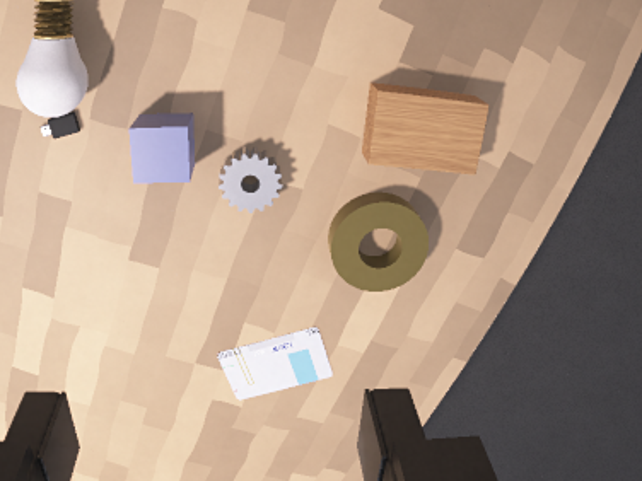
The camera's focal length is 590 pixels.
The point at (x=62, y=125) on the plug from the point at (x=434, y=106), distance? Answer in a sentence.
Measured point to point, the point at (x=62, y=125) on the plug and the point at (x=434, y=106) are 246 millimeters apart.
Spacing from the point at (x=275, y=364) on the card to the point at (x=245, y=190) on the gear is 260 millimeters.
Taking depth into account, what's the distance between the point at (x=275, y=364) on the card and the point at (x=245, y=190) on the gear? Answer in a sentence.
As the crow flies, the point at (x=275, y=364) on the card to the point at (x=245, y=190) on the gear is 260 millimeters.
